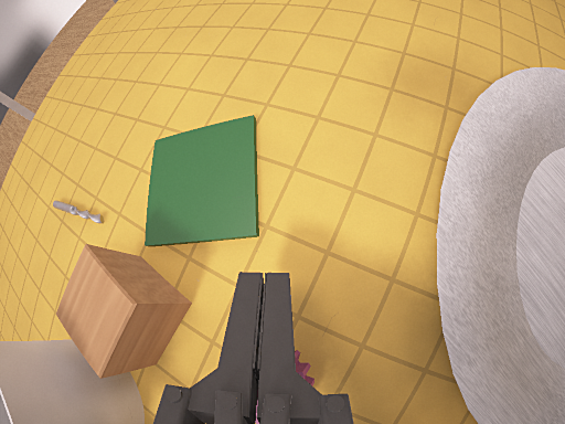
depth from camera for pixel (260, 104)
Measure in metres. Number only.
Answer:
0.165
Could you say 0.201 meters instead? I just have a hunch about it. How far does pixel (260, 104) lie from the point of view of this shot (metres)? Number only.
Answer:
0.165
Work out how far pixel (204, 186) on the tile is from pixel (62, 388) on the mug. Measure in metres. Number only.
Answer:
0.132
